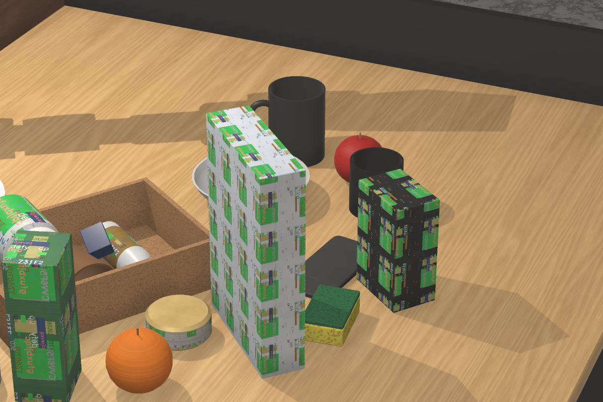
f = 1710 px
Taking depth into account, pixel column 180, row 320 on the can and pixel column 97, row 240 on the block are 0.19 meters apart.
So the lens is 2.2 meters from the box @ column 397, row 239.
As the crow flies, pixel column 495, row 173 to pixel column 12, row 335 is 0.87 meters.
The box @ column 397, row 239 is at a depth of 2.2 meters.
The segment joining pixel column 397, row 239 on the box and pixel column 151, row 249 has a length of 0.38 meters.
